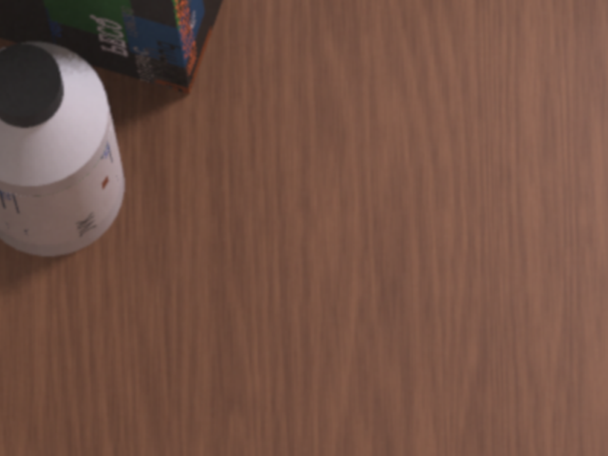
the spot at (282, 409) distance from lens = 222 cm.
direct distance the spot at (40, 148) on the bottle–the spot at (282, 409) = 16 cm.
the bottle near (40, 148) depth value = 215 cm.
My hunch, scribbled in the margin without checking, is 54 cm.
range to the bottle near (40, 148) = 215 cm.
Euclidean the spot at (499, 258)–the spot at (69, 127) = 20 cm.
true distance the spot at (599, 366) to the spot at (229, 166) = 17 cm.
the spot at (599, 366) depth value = 222 cm.
